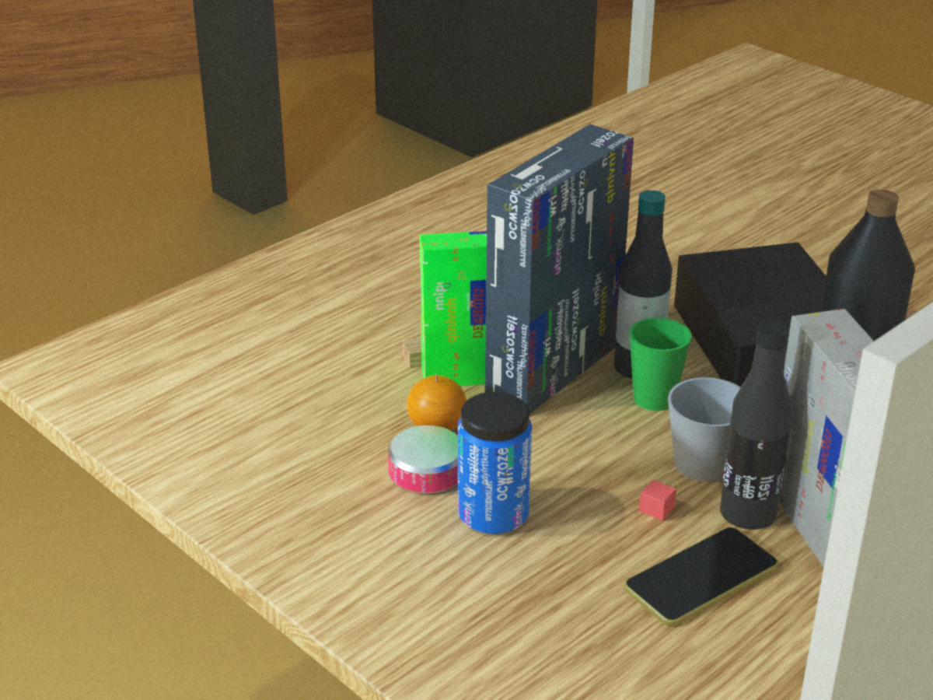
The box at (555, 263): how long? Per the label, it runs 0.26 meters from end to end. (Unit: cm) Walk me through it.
True span = 26.0 cm (from the question)
So the length is 26.0 cm.
